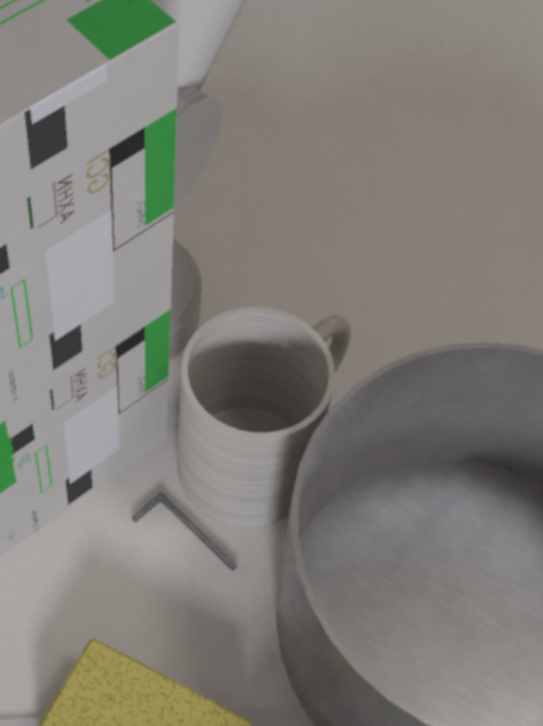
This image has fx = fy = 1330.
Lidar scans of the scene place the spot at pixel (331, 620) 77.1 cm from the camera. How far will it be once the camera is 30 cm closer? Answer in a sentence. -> That comes to 47.1 cm.
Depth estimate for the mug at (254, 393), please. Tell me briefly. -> Depth: 82.8 cm.
